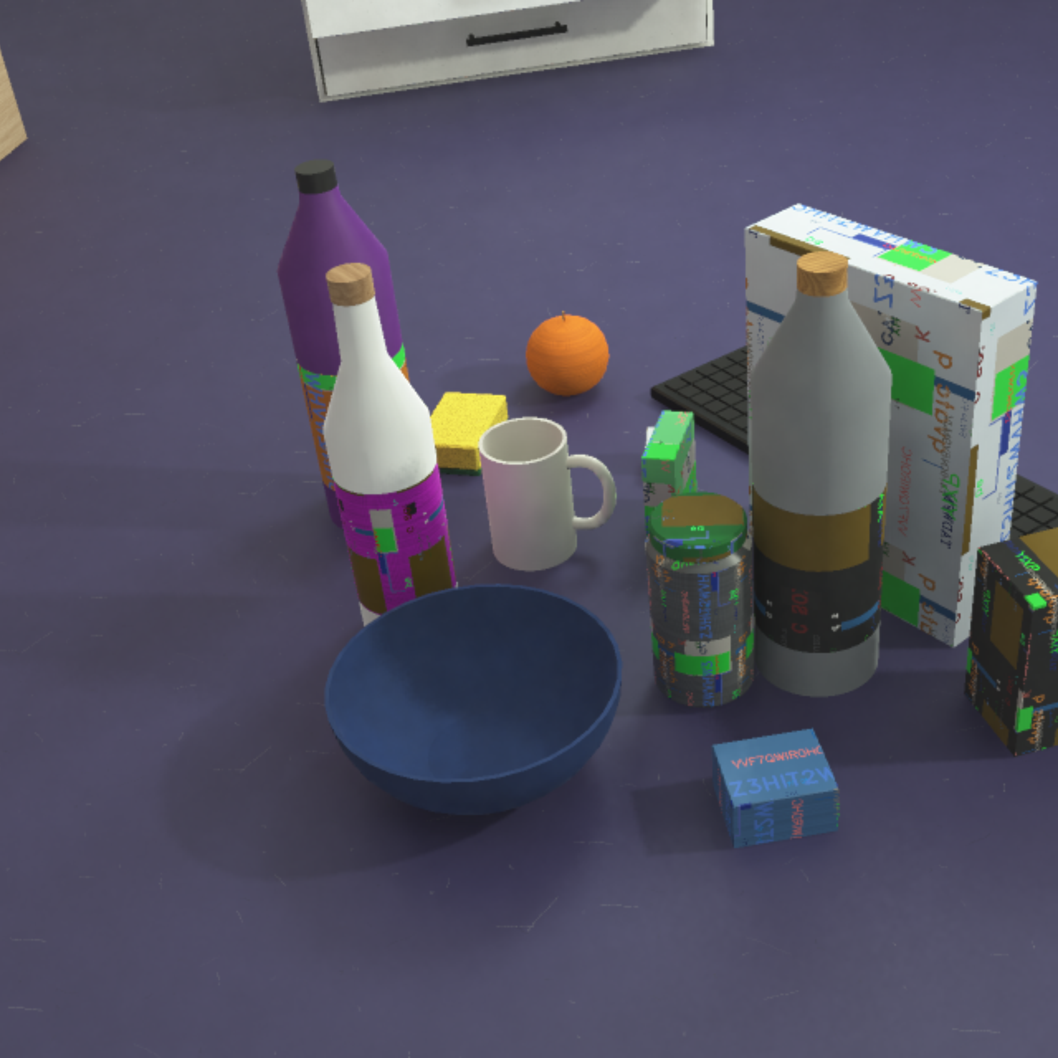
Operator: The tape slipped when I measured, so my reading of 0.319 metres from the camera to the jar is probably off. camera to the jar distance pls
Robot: 0.957 metres.
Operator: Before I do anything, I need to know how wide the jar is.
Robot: 0.067 metres.
